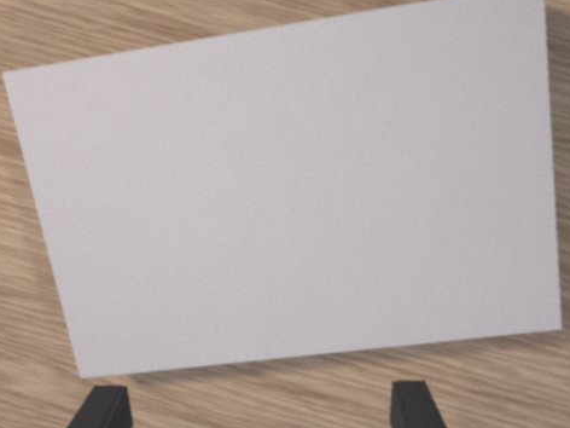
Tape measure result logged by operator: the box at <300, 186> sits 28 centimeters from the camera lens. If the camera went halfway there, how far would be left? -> 14 centimeters
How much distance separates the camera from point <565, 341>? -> ~32.1 centimeters
